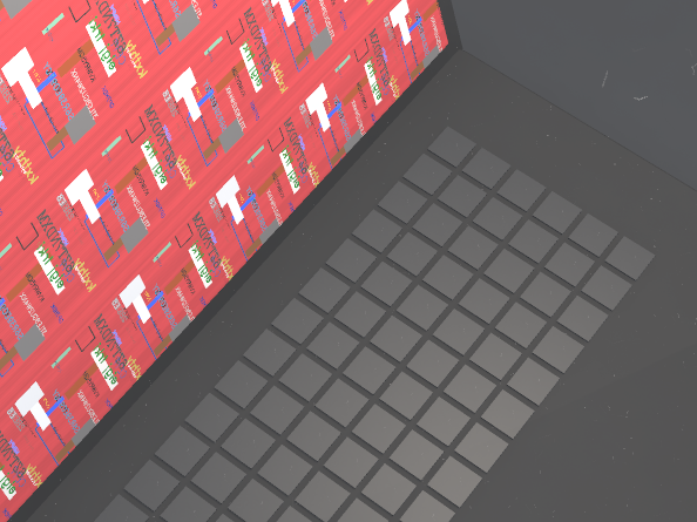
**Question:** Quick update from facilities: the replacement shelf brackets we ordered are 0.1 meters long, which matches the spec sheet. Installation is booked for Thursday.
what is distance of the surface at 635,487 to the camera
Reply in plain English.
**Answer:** Maybe 0.662 meters.

